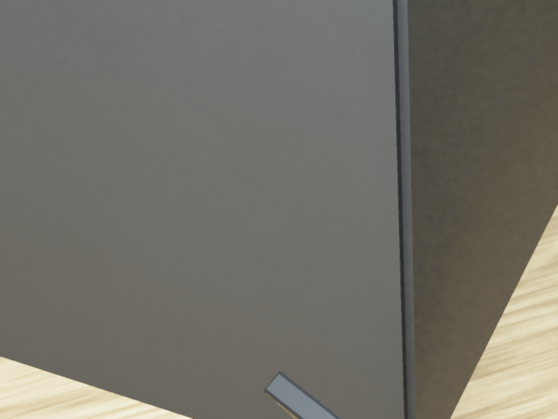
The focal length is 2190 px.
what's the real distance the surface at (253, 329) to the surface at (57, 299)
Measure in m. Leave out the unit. 0.09
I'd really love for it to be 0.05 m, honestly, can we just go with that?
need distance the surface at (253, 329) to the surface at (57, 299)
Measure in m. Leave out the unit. 0.09
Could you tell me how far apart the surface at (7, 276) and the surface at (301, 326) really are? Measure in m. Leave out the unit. 0.134
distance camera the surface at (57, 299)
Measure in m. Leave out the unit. 0.881
